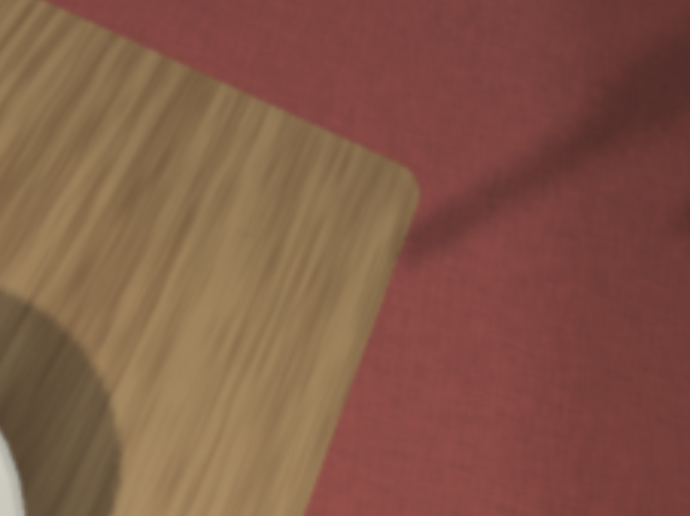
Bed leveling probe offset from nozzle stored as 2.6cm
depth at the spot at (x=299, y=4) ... 37.2cm
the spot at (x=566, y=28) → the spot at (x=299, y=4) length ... 15.9cm
